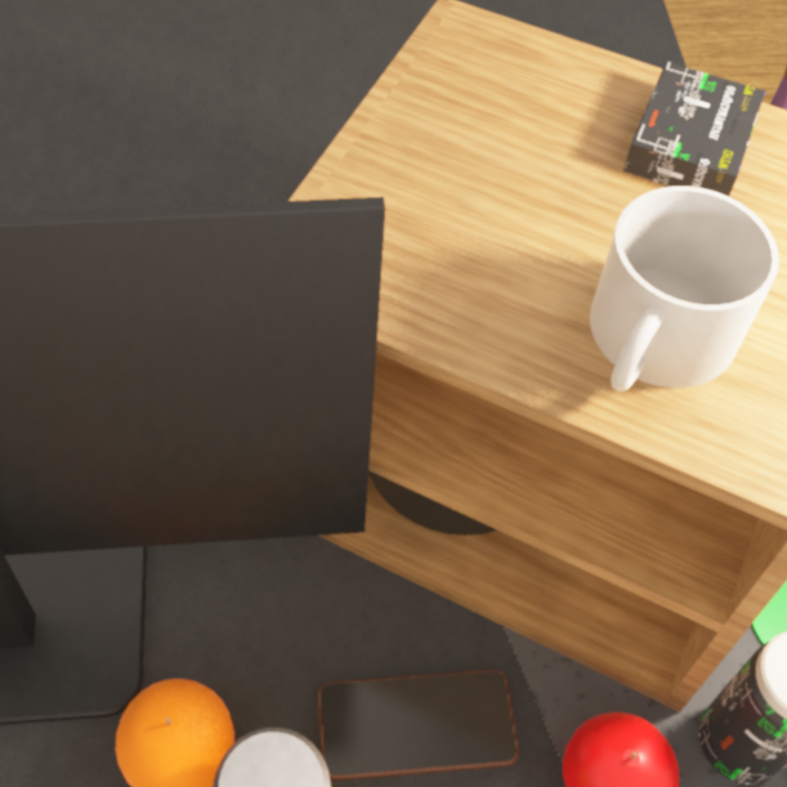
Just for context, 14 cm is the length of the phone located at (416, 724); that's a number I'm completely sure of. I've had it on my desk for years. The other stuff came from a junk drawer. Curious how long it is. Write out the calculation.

Physical size = 14.0 cm (as stated)
There's nothing to calculate: the length is 14.0 cm.
